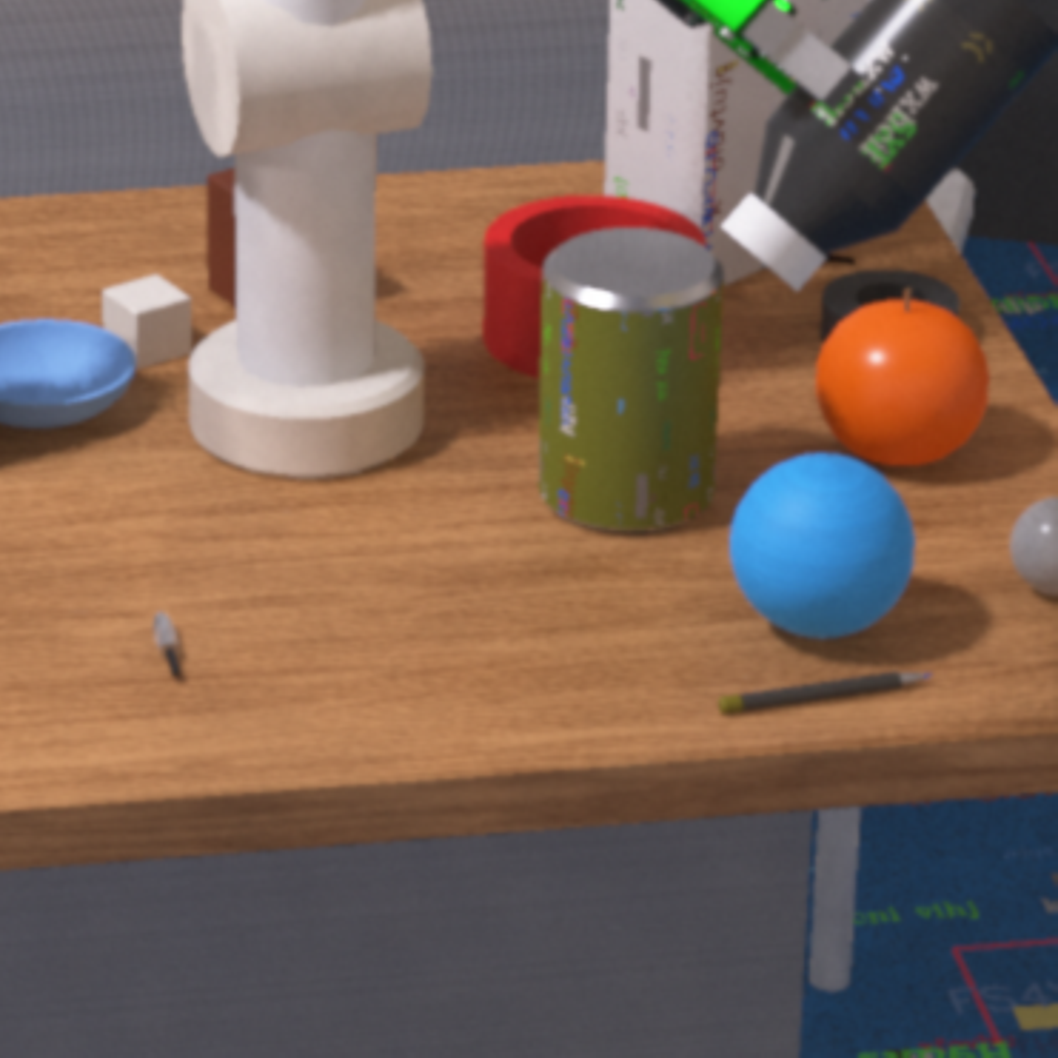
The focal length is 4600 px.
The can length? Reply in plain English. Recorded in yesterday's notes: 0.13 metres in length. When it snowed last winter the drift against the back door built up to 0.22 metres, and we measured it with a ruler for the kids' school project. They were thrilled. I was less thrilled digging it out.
0.13 metres.
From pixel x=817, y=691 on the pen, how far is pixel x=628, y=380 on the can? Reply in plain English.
Straight line: 0.17 metres.
